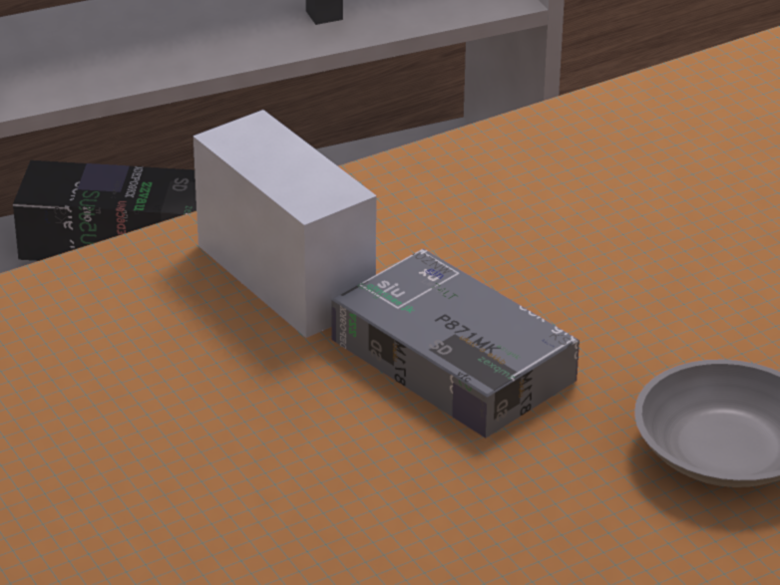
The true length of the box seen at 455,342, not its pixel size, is 9.8 centimeters.
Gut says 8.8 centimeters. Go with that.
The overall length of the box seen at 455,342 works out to 9.8 centimeters.
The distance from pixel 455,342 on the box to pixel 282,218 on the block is 9.4 centimeters.
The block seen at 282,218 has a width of 10.2 centimeters.
